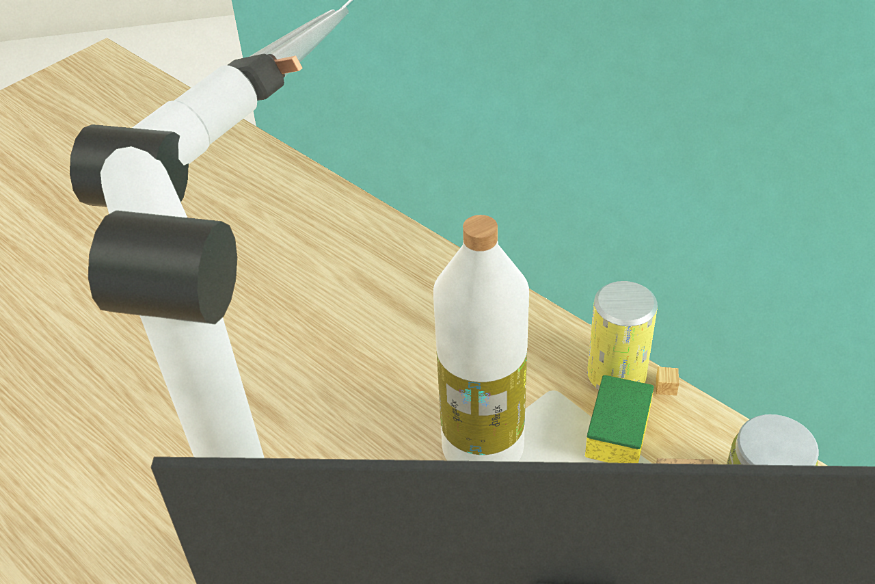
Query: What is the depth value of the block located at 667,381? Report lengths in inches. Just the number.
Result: 45.1
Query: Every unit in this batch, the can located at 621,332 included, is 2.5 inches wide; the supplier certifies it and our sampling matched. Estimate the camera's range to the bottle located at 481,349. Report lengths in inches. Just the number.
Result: 37.4
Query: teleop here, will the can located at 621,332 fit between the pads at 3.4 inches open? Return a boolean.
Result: true
